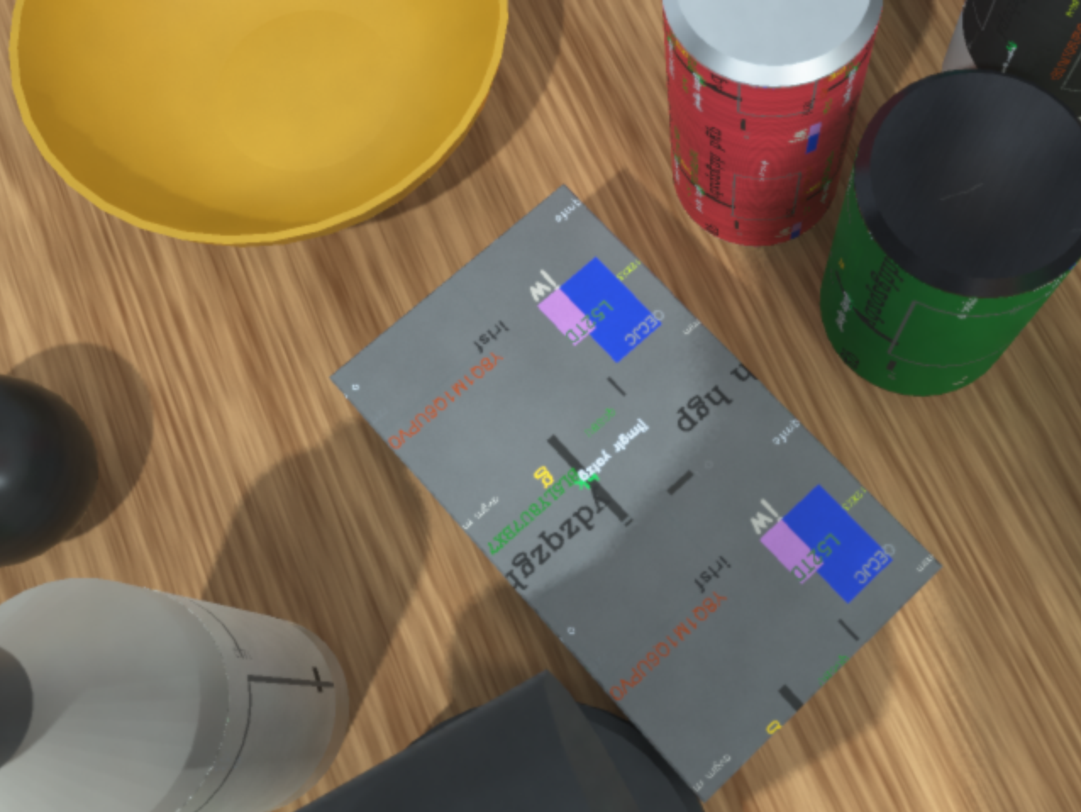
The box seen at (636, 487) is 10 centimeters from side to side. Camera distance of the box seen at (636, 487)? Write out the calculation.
True span = 10.0 cm (from the question)
Endpoints: (517, 589), (744, 366)
Apparent span = √((744 − 517)² + (589 − 366)²) = 318 px
Focal length ≈ 1110 px
Distance from the camera = focal length × true span ÷ apparent span = 1110 × 10.0 ÷ 318 = 34.9 cm
